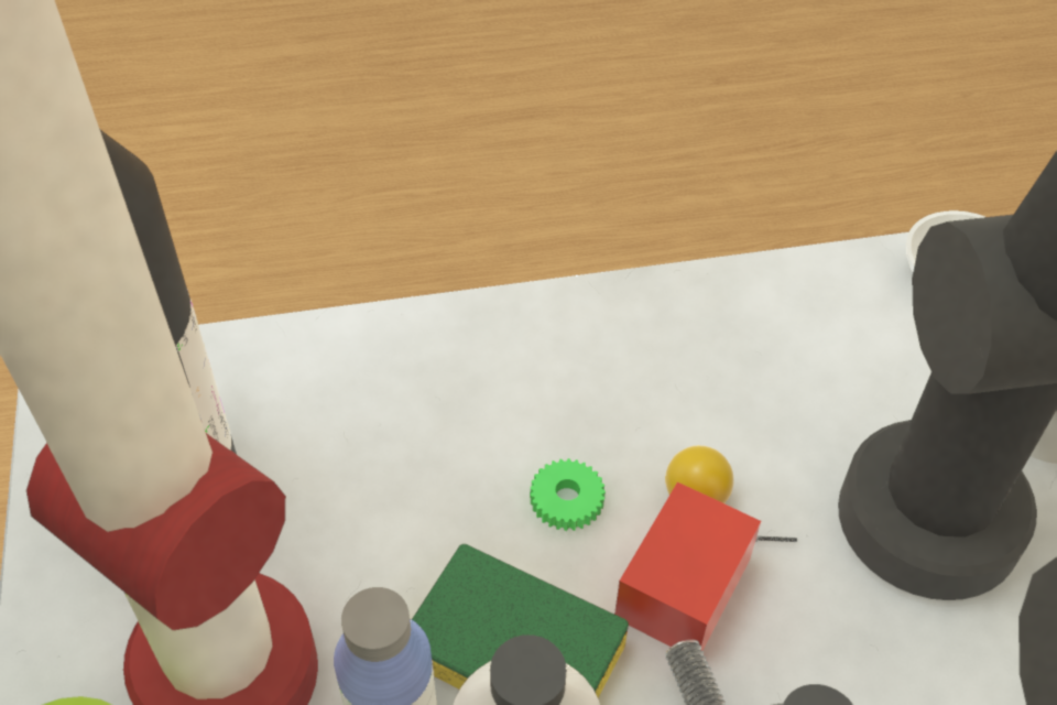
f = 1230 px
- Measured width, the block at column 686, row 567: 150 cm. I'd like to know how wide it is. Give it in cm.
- Roughly 5.4 cm. The 150 cm figure must have the wrong number or unit.
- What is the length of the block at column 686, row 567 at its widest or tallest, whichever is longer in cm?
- I'd put the block at column 686, row 567 at 8.2 cm.
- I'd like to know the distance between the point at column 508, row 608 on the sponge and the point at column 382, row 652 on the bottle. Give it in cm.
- Around 13.1 cm, point to point.
